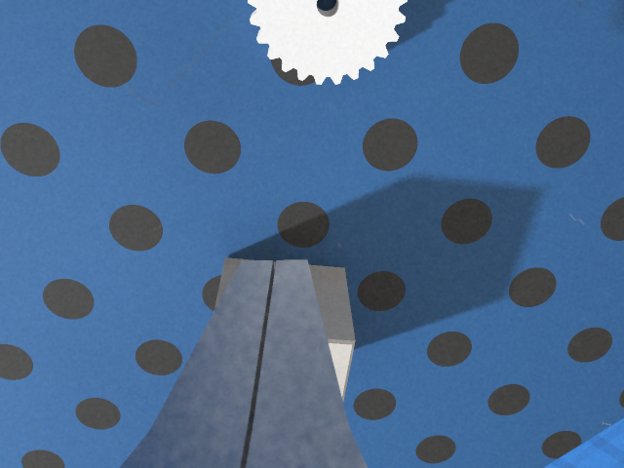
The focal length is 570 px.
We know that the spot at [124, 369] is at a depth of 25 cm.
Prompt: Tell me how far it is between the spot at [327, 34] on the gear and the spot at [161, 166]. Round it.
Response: Going straight from the spot at [327, 34] on the gear to the spot at [161, 166] covers 8 cm.

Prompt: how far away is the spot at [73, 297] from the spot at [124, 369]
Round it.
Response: As the crow flies, the spot at [124, 369] to the spot at [73, 297] is 4 cm.

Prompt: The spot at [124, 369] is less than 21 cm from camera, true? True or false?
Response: false

